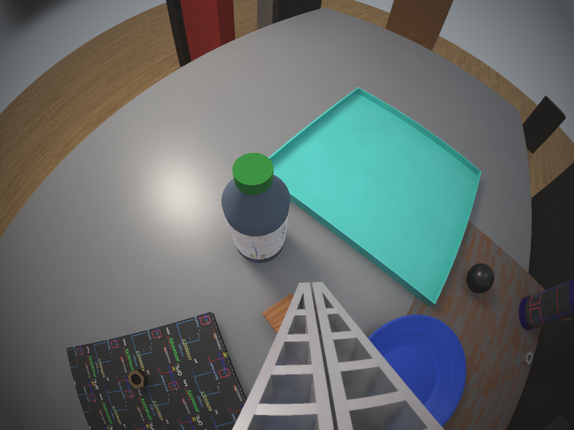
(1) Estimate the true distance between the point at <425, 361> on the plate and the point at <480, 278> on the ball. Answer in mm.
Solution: 128
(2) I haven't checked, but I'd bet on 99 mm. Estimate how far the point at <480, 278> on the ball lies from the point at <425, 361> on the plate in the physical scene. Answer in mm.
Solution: 128
